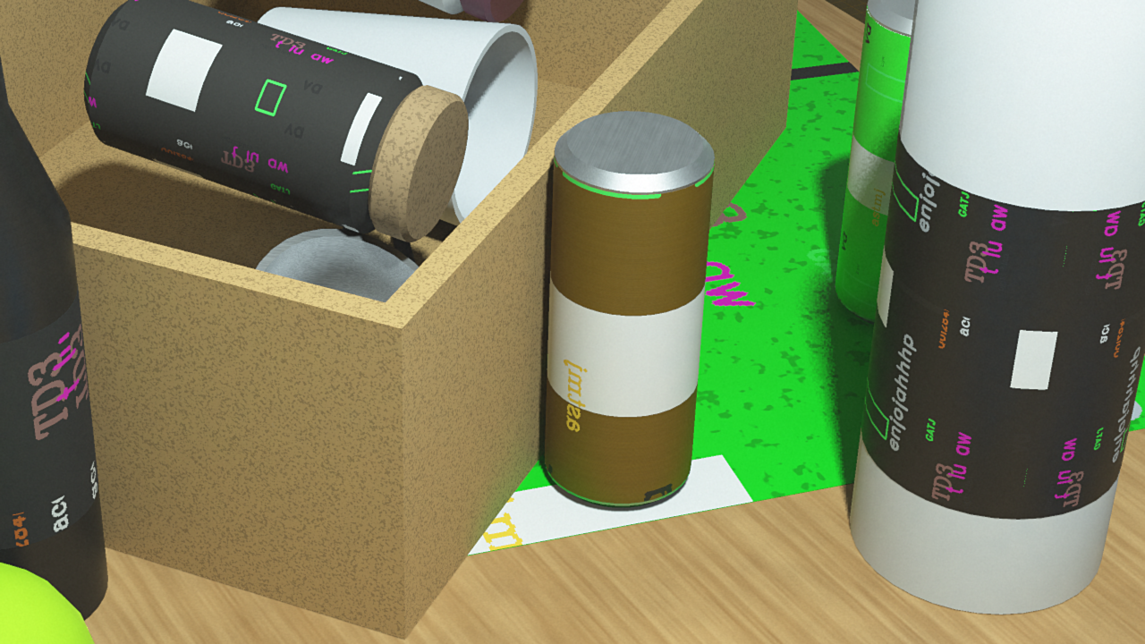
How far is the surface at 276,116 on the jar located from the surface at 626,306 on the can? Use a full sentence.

As the crow flies, the surface at 276,116 on the jar to the surface at 626,306 on the can is 0.149m.

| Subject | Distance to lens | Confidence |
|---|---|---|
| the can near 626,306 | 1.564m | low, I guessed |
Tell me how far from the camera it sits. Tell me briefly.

The camera is separated from the can near 626,306 by 0.724m.

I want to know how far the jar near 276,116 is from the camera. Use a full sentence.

The distance from the camera to the jar near 276,116 is 0.775m.

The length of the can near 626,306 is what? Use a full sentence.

The span of the can near 626,306 along its longest direction is 0.14m.

